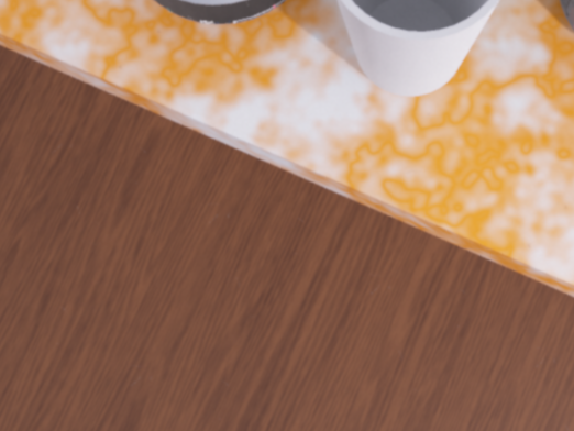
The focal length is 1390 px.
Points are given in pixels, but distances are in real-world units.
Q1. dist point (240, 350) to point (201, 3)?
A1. Around 69.3 cm, point to point.

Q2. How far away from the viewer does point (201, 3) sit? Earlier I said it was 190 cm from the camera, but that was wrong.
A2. The depth is 57.3 cm.

